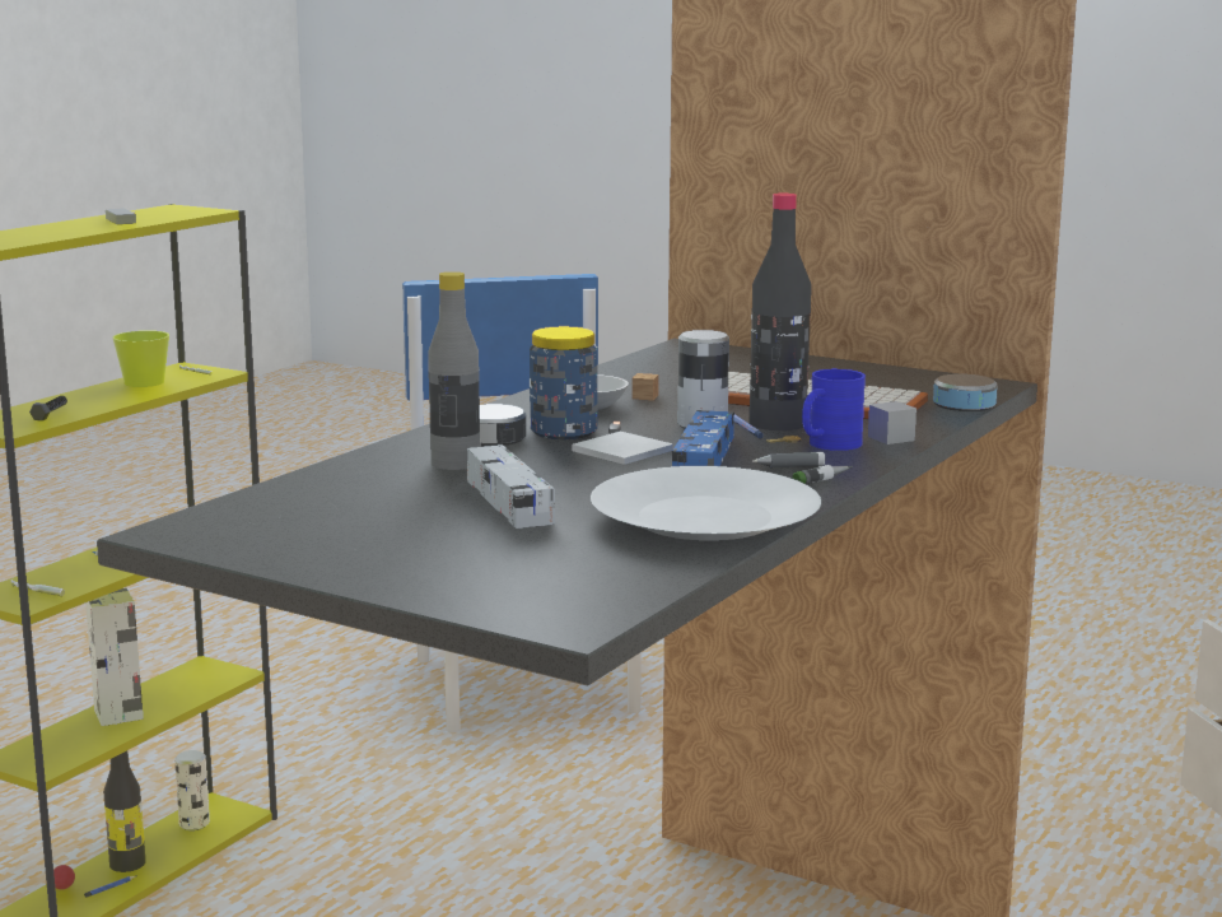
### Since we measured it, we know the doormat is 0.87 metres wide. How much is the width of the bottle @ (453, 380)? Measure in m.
0.06 metres, roughly.

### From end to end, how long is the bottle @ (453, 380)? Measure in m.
I'd say 0.23 metres.

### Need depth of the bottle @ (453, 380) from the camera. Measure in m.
2.04 metres.

